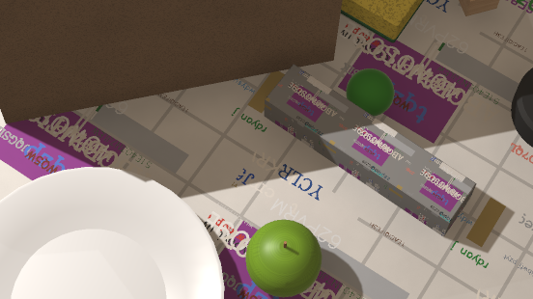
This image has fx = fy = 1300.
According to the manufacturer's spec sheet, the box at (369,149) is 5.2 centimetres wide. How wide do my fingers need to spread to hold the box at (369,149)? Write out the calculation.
True size ≈ 5.2 cm (your figure)
So the width is 5.2 cm.
